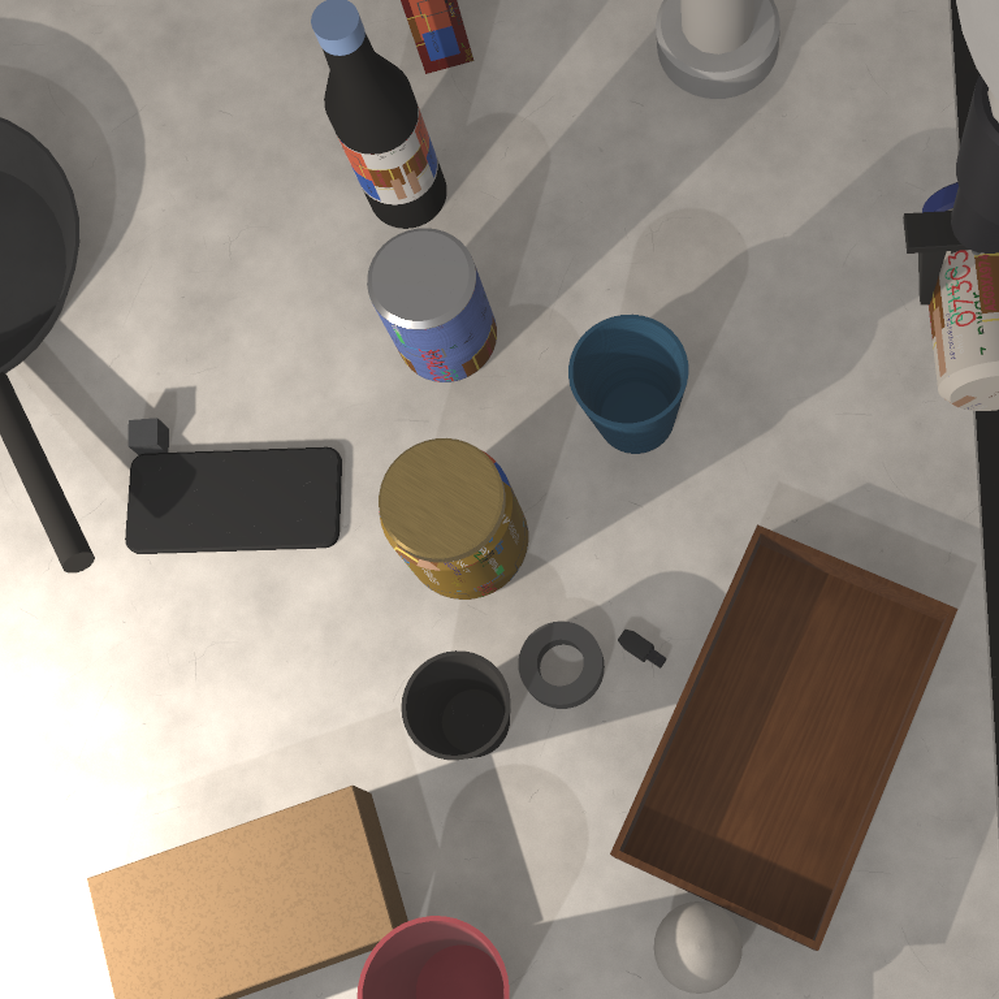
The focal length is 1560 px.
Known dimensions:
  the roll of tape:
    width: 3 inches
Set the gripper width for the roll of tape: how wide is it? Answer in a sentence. For the roll of tape, the width is 3 inches.
